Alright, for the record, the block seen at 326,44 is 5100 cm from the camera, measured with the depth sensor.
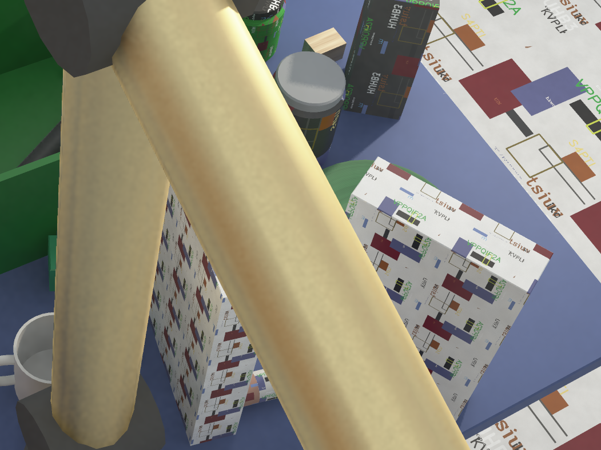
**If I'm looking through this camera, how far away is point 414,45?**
154.4 cm

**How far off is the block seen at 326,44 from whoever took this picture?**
5100 cm can't be right. It looks like about 166.7 cm.

